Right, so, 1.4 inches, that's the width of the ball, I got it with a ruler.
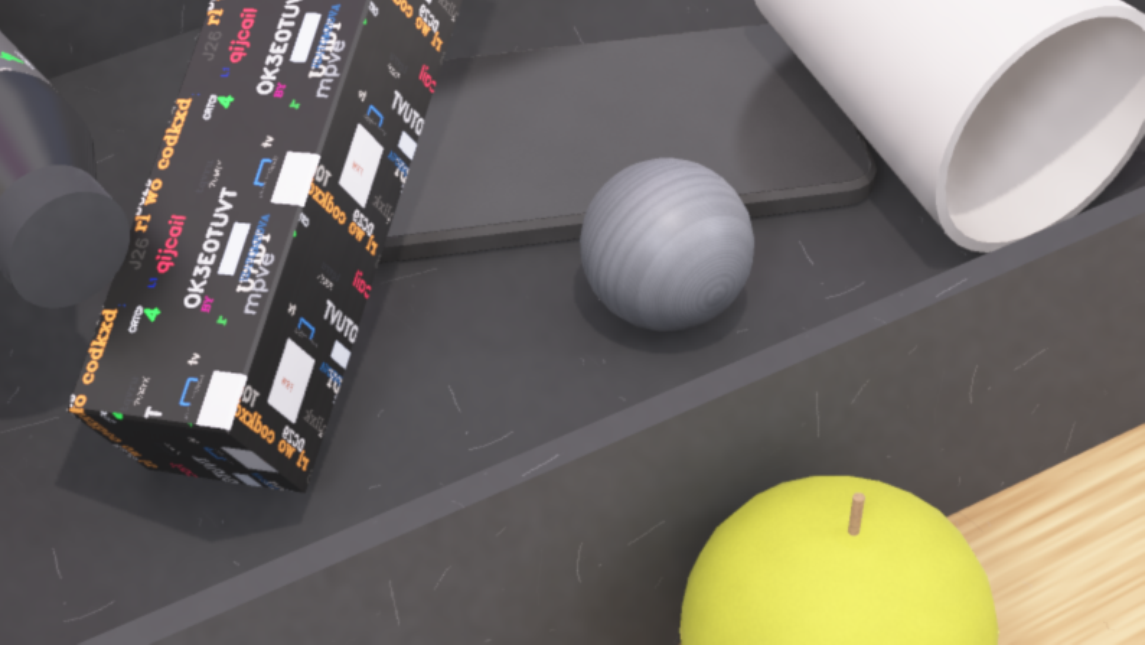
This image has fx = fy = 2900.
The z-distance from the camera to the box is 22.3 inches.
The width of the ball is 1.4 inches.
